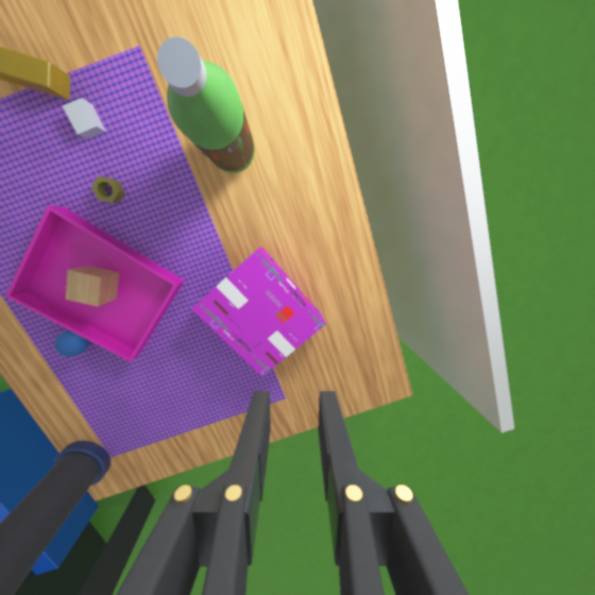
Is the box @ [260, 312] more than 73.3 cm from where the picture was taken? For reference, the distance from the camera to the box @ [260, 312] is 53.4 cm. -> No
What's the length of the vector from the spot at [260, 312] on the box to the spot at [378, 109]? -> 52.6 cm
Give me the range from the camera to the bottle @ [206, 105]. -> 29.8 cm
